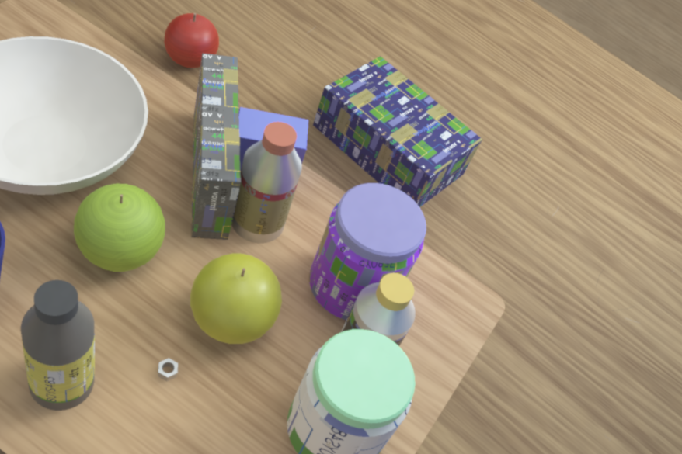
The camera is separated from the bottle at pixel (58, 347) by 23.1 inches.
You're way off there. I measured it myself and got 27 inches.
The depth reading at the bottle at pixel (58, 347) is 27 inches.
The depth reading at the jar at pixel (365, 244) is 32 inches.
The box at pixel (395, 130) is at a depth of 39.9 inches.
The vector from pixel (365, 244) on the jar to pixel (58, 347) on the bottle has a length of 12 inches.
